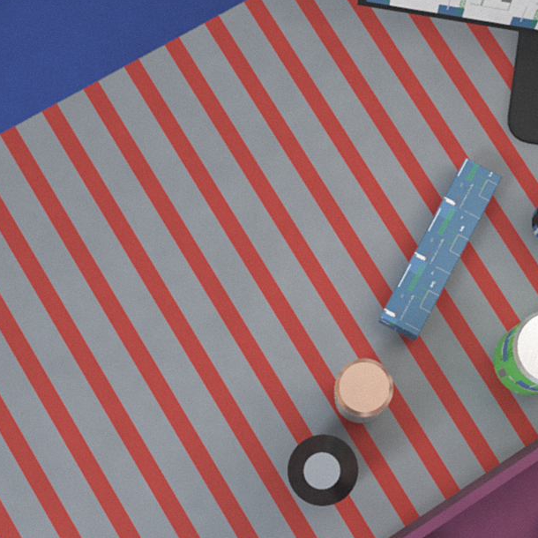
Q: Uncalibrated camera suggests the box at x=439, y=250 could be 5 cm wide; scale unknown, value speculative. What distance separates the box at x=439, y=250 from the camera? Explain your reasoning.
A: Real span ≈ 4.2 cm
Opposite edges: (422, 239), (457, 259)
Span in pixels = sqrt((457 - 422)^2 + (259 - 239)^2) = 40 px
Focal length ≈ 870 px
Distance from the camera = focal length * real span / span in pixels = 870 * 4.2 / 40 = 91.3 cm
